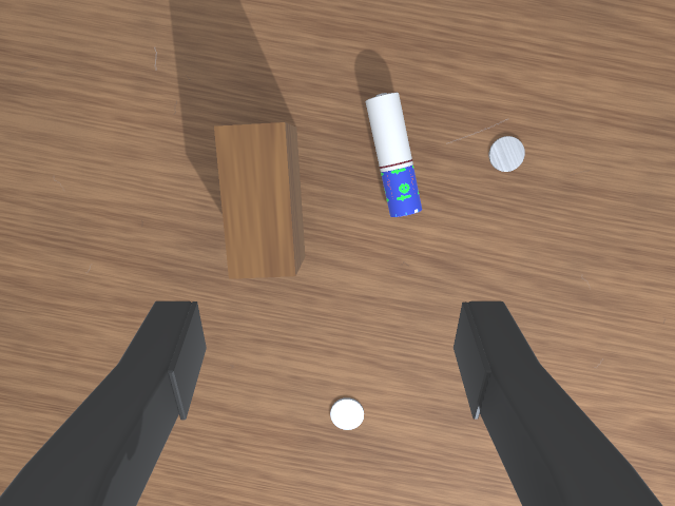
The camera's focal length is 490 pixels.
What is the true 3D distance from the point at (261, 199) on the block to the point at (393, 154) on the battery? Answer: Estimated: 7.6 cm.
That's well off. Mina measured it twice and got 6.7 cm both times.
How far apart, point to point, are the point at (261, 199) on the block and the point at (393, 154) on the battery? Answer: Based on your figure, 6.7 cm.
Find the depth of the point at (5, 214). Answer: It's 26.3 cm away.
